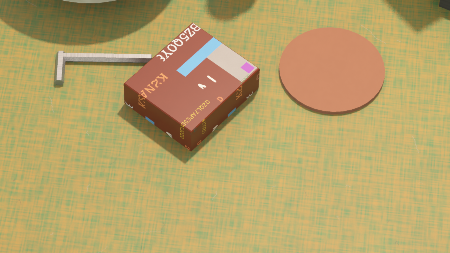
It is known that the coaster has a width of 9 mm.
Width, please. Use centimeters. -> 9 mm can't be right. It looks like about 9 cm.
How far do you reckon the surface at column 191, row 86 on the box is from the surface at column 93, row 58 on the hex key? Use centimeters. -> About 10 cm apart.
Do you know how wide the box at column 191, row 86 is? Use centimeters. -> Roughly 9 cm.
